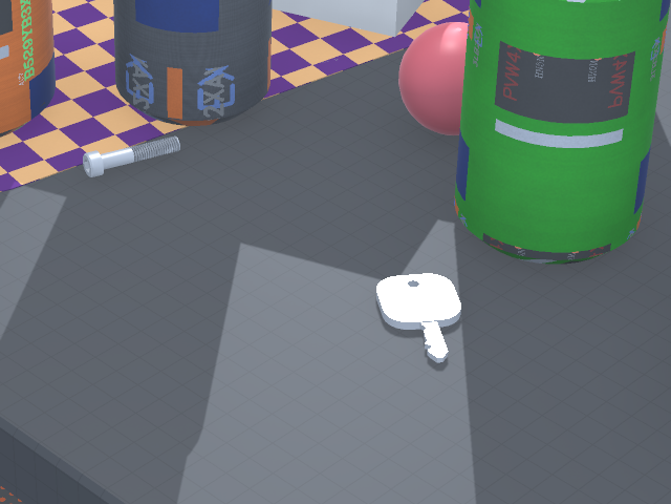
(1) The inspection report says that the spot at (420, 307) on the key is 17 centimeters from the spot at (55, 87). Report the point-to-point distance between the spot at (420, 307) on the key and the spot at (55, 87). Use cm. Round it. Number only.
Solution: 17
